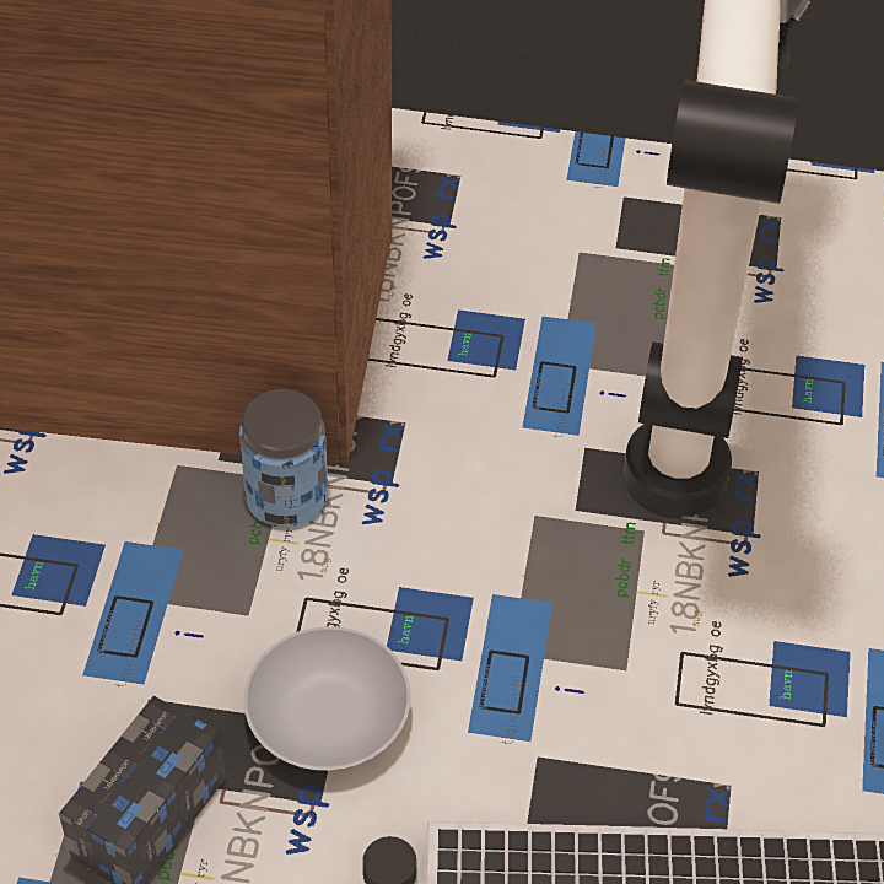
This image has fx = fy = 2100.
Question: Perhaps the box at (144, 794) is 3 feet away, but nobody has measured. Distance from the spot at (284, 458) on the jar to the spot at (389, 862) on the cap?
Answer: 1.2 feet

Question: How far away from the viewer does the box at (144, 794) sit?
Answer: 5.4 feet

